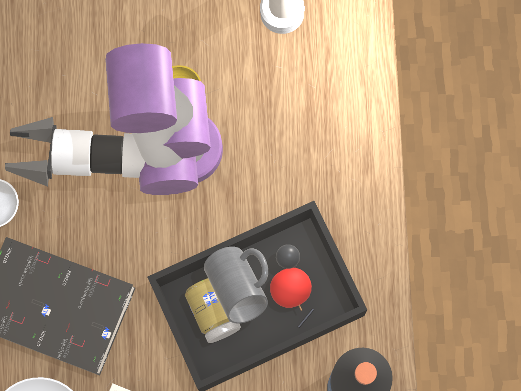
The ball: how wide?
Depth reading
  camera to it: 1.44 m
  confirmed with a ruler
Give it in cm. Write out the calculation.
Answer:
Distance = 144.0 cm (as stated)
Edge pixels: (276, 256), (299, 256)
Span in the image = 299 - 276 = 23 px
Focal length ≈ 1170 px
Physical span = distance * span in the image / focal length = 144.0 * 23 / 1170 = 2.8 cm
